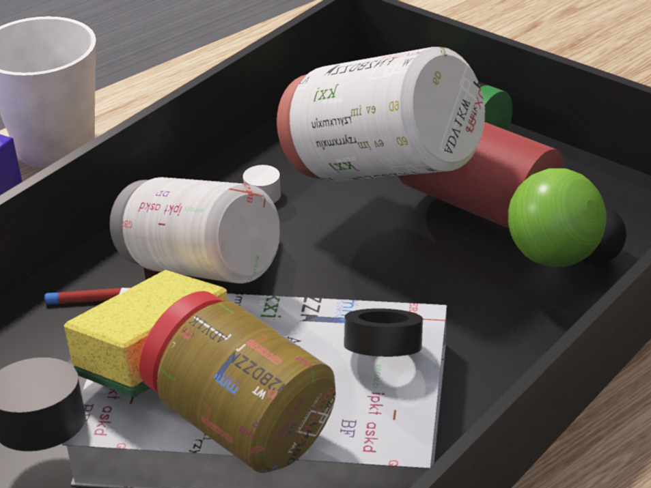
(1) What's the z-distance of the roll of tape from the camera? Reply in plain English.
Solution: The distance between the lens and the roll of tape is 871 mm.
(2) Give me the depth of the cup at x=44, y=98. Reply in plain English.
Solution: Measured from the camera, the cup at x=44, y=98 is 1096 mm away.
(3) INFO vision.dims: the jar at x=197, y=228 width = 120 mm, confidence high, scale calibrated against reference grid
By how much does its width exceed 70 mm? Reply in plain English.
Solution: That would be 50 mm.
